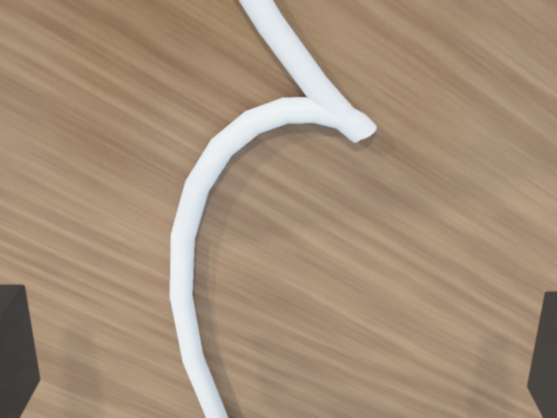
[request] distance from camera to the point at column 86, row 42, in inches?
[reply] Roughly 5.7 in.
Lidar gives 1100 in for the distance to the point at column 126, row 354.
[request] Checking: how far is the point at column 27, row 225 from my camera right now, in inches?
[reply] 6.6 in or so.
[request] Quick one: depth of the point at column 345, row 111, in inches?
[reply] The depth is 5.9 in.
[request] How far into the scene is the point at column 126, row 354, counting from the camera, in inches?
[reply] It looks closer to 7.6 in, so I'd double-check that 1100 in.
